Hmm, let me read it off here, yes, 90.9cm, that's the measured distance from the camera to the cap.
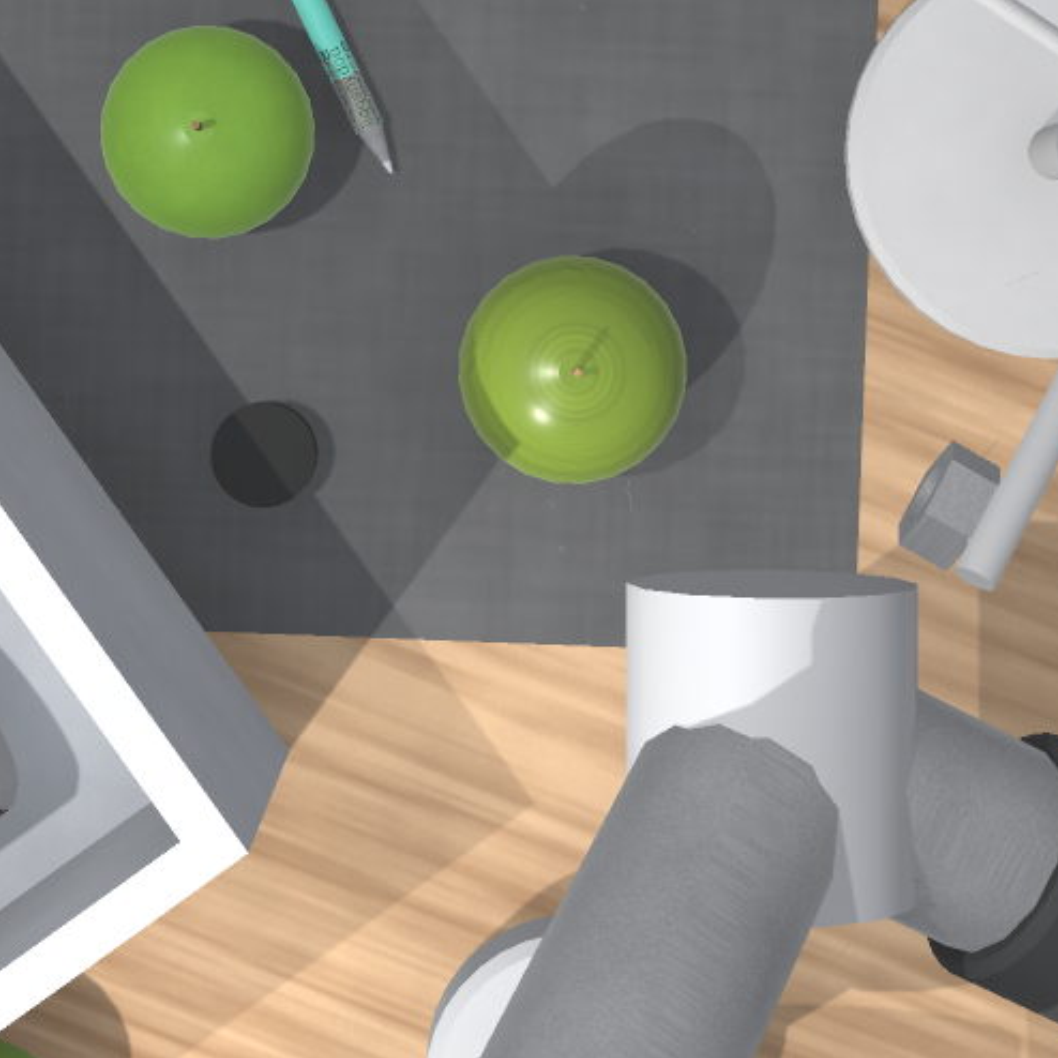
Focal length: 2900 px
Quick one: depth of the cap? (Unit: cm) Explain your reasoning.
Distance from the camera = 90.9 cm (given)
So the depth is 90.9 cm.
